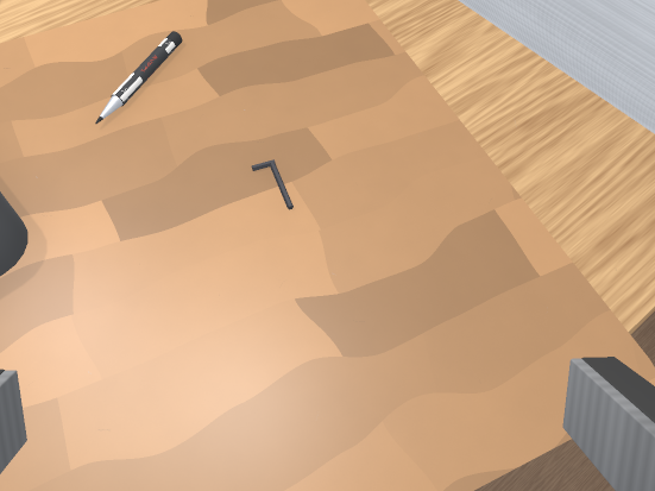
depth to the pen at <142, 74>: 433 mm.
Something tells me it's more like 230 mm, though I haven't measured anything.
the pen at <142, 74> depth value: 433 mm.
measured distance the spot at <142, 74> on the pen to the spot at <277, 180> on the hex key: 143 mm.
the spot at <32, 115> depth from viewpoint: 421 mm.
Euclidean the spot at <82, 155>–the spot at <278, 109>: 145 mm.
